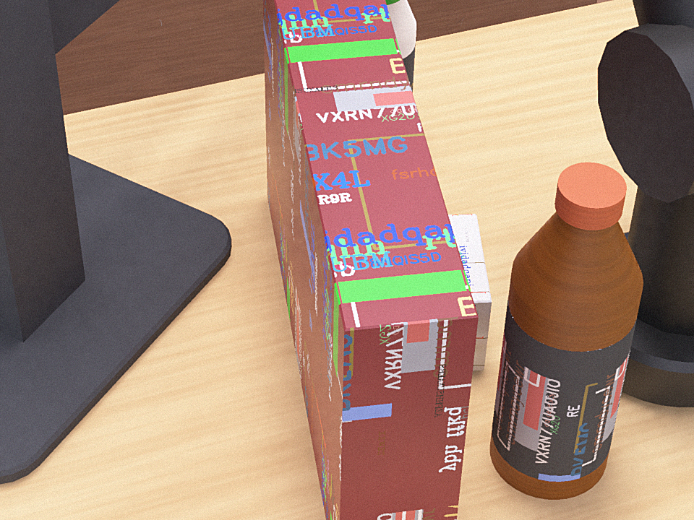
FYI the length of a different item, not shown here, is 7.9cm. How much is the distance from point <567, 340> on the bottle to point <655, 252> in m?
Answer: 0.112
